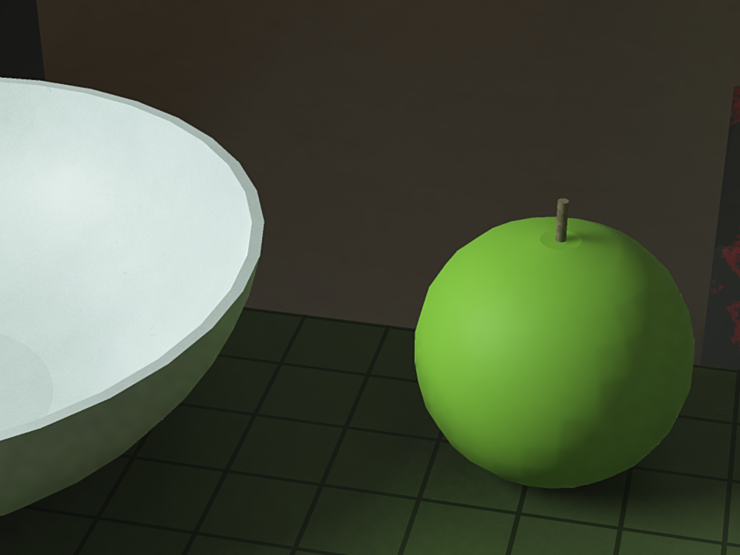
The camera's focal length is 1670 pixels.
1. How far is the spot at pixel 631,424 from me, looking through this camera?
~37.5 cm
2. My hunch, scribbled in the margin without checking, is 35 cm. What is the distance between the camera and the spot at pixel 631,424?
~37.5 cm
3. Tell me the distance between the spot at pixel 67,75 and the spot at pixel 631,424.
~226.2 cm
